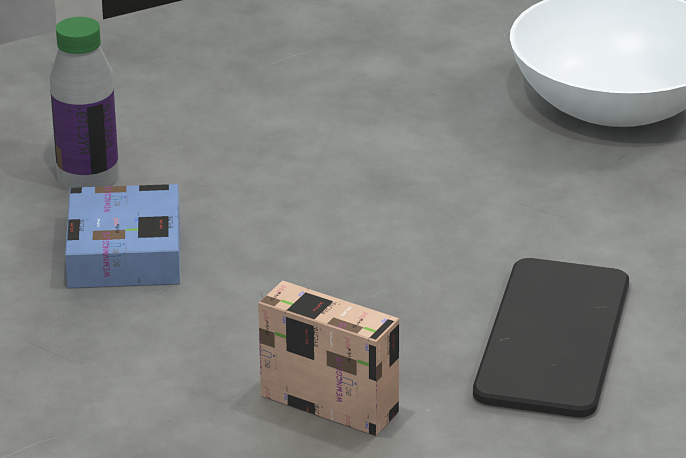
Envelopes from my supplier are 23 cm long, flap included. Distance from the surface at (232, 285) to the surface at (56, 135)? About 19 cm.
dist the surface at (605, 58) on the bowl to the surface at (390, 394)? About 48 cm.
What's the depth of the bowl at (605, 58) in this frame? About 189 cm.
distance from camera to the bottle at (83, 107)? About 171 cm.
